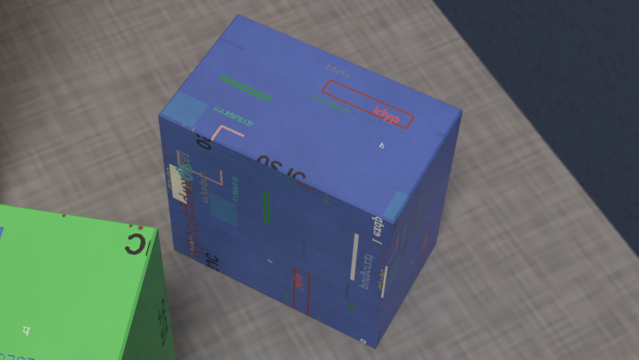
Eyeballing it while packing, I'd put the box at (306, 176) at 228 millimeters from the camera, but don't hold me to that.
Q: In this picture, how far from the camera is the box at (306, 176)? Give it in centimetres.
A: About 42.4cm.
